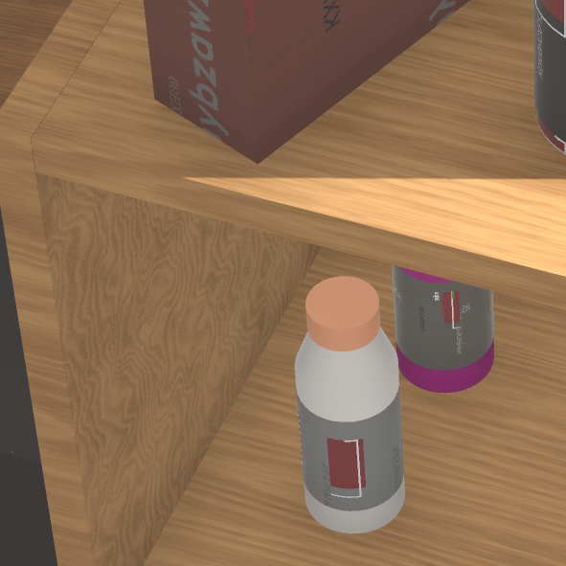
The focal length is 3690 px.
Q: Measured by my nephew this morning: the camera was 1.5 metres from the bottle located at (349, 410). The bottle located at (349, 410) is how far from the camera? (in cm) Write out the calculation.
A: Depth ≈ 150.0 cm (your figure)
So the depth is 150.0 cm.
